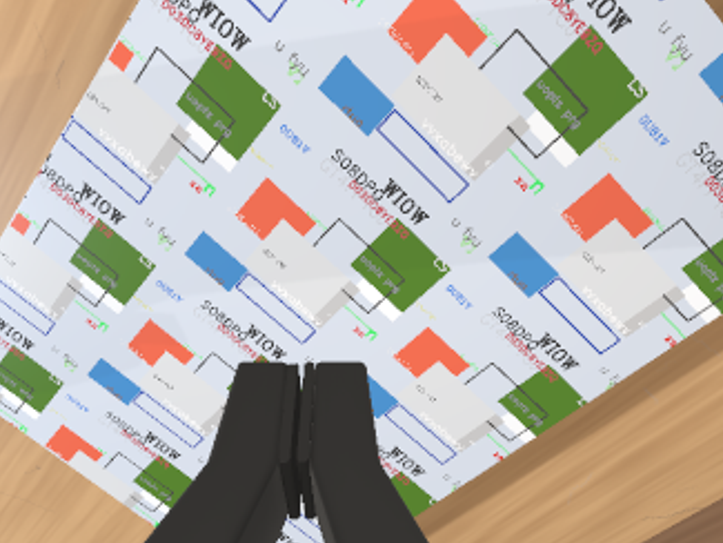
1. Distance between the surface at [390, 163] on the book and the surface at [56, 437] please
0.159 m.
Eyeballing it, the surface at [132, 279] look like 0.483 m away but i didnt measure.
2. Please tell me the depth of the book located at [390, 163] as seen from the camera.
0.153 m.
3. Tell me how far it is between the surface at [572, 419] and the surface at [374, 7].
0.146 m.
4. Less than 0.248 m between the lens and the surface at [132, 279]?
Yes.
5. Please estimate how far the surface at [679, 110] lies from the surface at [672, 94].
0.004 m.
